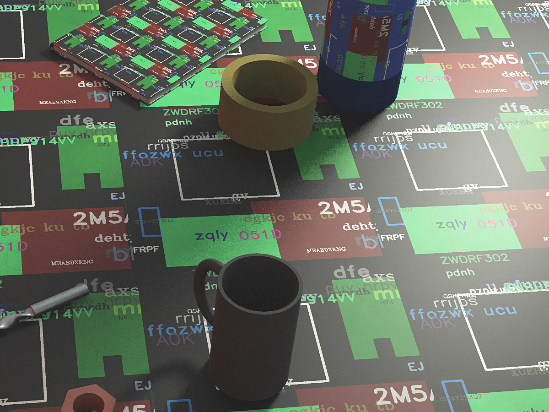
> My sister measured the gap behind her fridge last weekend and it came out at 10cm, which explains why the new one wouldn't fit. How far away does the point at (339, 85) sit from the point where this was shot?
Around 135.7cm
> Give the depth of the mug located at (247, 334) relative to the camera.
Around 101.6cm
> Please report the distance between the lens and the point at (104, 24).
Around 142.3cm
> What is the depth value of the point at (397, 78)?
Around 136.7cm
